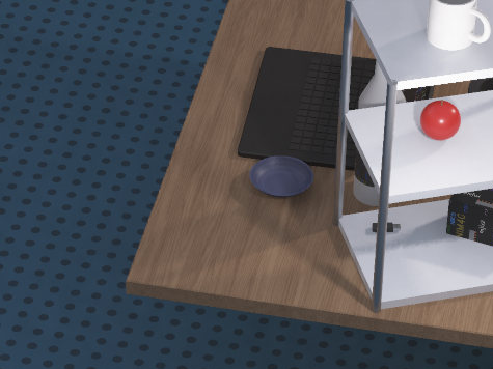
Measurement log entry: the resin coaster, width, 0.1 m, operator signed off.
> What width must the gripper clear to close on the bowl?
It's about 0.1 m across.
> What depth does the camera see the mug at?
Roughly 3.63 m from the viewpoint.
